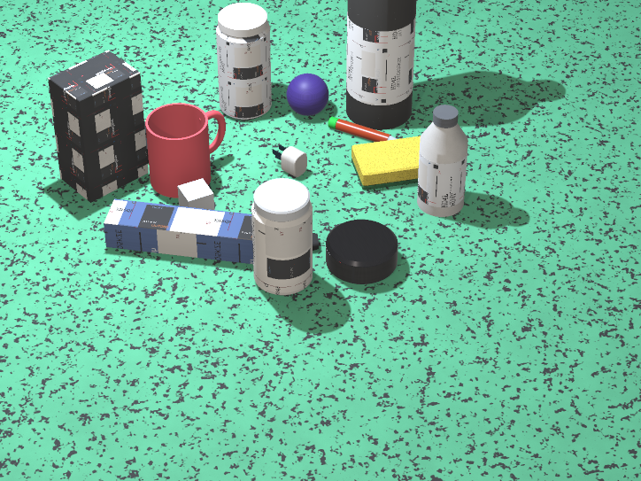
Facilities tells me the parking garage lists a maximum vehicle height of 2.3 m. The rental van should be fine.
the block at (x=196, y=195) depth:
1.9 m
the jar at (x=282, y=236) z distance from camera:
1.8 m
